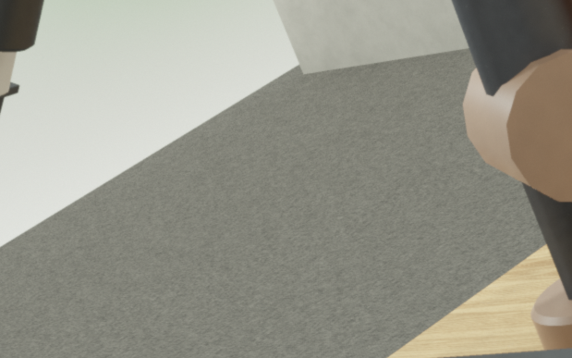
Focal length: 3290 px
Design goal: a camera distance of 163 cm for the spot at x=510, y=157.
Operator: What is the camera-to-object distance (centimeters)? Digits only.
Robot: 209
